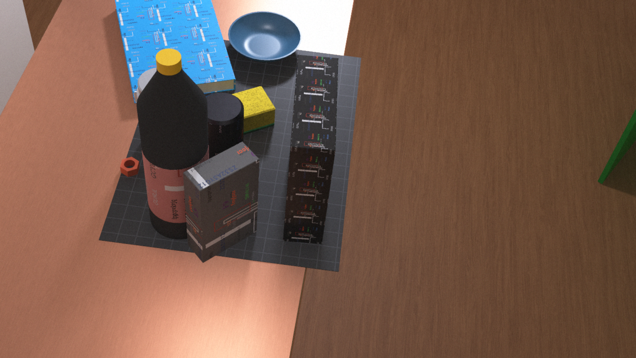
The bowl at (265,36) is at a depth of 1.497 m.
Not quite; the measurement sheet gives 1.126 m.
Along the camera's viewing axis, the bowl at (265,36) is 1.126 m out.
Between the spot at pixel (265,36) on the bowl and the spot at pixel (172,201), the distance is 0.352 m.
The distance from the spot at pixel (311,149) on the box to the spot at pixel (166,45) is 0.363 m.
